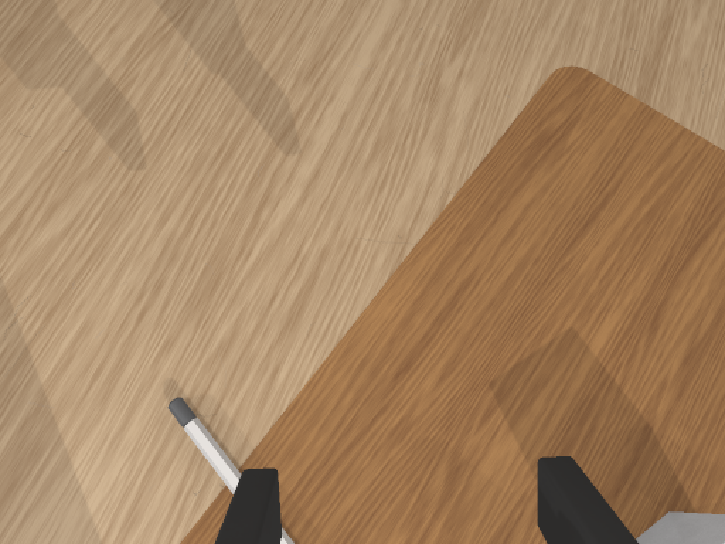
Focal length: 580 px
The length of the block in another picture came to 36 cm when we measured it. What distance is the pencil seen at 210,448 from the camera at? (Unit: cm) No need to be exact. 25 cm
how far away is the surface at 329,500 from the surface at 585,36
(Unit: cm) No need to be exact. 31 cm
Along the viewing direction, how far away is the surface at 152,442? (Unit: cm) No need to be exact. 26 cm
